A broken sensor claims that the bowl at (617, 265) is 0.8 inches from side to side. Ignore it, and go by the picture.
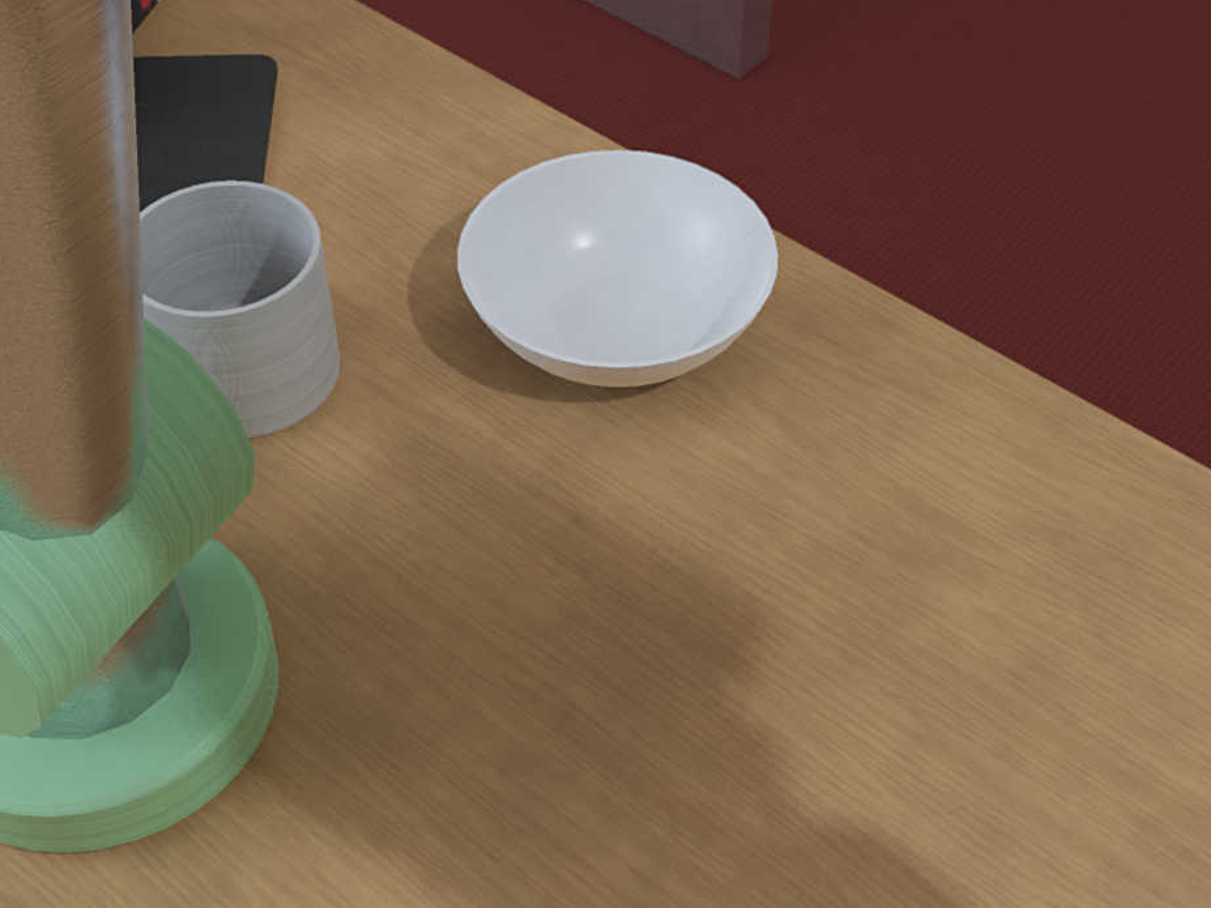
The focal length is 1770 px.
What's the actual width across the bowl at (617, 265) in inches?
Around 5.9 inches
